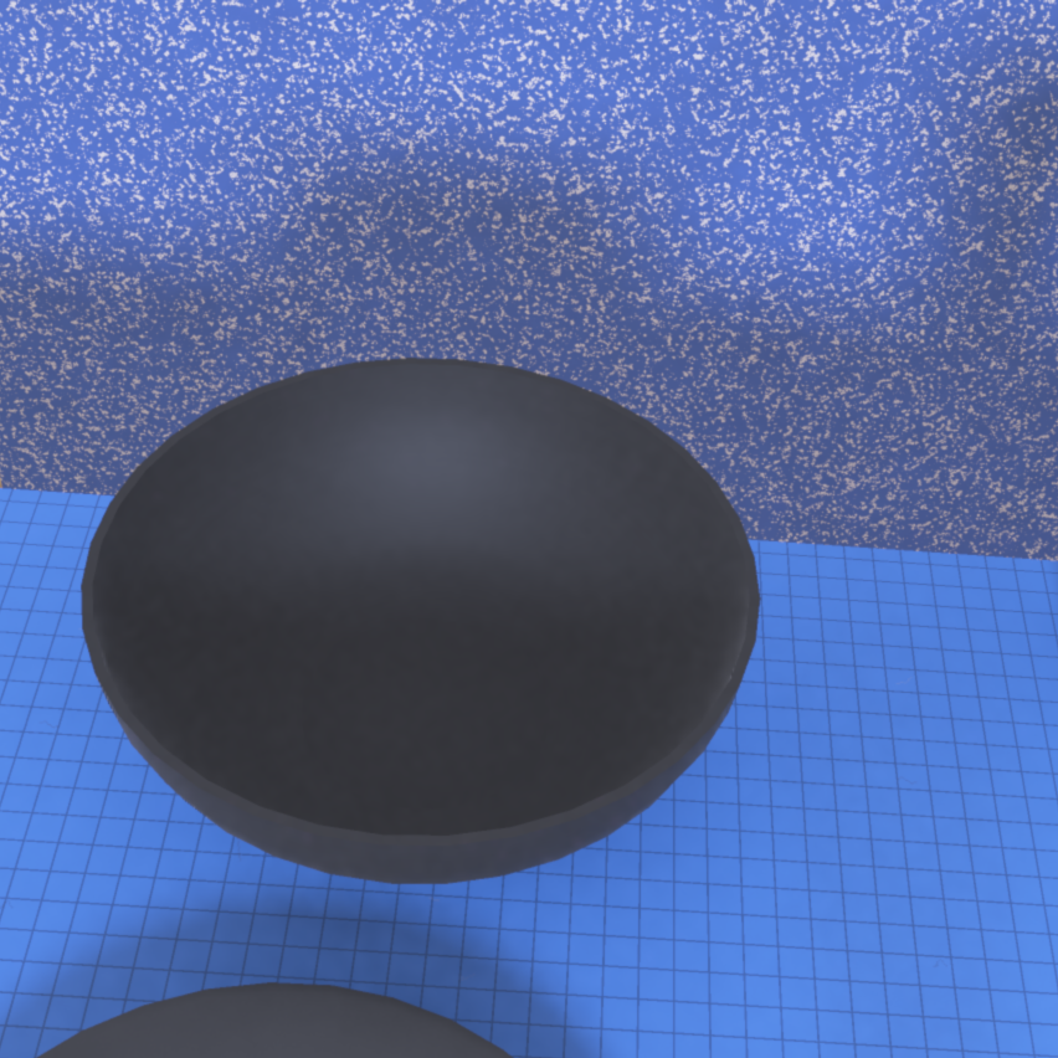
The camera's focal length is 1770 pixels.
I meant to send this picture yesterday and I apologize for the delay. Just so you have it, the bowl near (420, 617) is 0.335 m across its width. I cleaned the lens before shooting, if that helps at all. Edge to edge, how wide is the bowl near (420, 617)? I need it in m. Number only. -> 0.335
